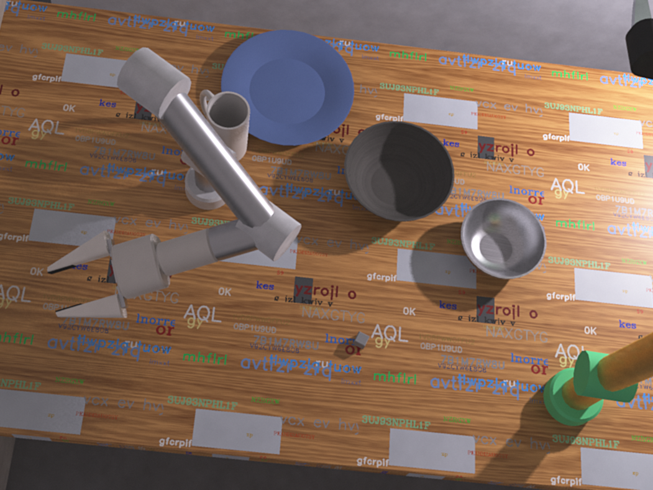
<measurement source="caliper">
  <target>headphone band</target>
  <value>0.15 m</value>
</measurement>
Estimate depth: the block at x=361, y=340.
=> roughly 1.42 m
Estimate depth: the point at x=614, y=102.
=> roughly 1.65 m
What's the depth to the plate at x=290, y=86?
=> roughly 1.58 m
